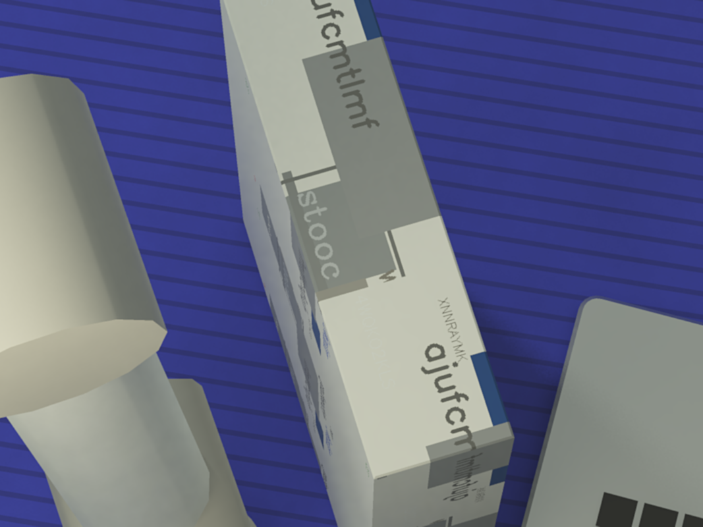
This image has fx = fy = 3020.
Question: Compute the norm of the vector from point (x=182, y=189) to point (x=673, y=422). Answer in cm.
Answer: 25.6 cm

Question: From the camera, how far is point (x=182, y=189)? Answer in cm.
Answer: 142.9 cm

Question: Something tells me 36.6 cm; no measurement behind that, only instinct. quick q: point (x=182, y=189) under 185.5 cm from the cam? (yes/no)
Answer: Yes

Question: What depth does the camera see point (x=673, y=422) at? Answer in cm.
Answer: 138.3 cm

